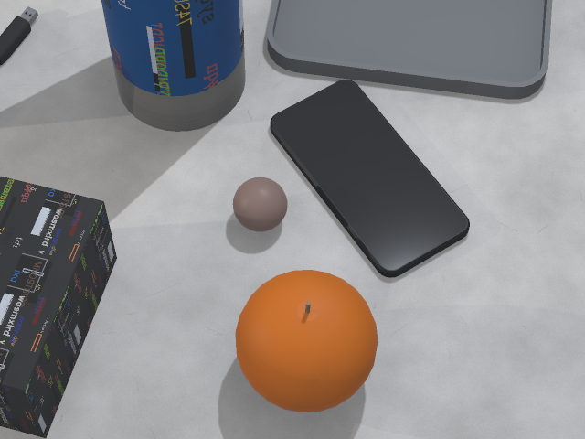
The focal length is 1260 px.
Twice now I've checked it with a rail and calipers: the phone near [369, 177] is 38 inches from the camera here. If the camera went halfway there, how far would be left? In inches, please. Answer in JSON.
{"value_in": 19}
